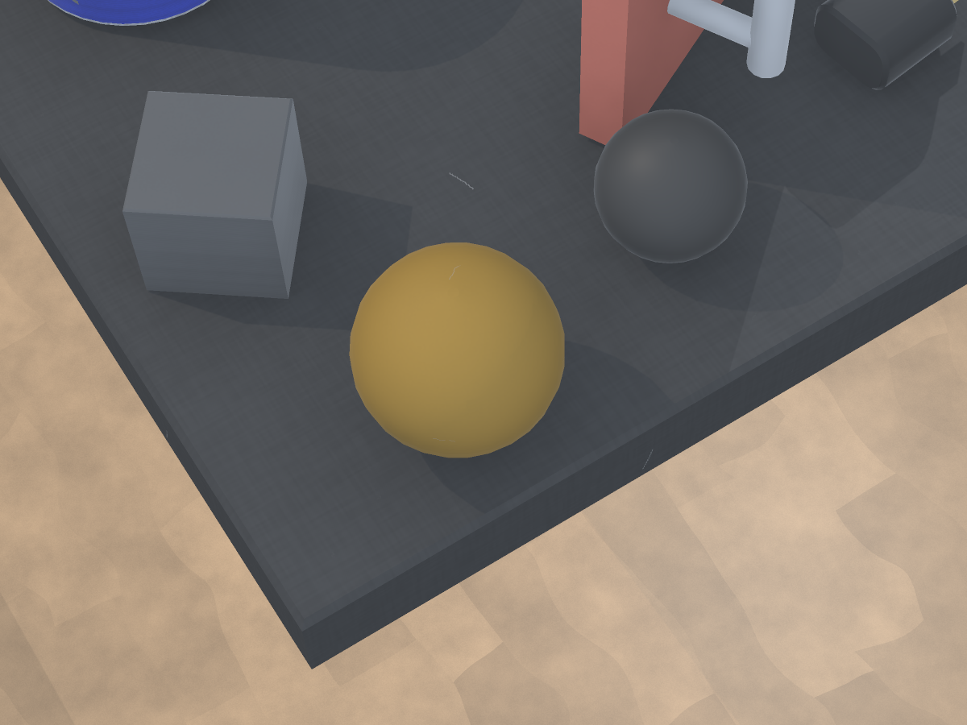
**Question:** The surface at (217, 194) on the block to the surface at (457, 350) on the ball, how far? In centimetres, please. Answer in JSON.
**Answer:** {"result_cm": 8.8}

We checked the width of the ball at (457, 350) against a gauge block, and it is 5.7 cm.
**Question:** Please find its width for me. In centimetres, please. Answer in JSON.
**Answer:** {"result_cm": 5.7}

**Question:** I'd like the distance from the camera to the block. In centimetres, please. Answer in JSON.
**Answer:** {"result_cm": 58}

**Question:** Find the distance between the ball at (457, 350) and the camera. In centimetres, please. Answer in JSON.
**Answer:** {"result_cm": 53.8}

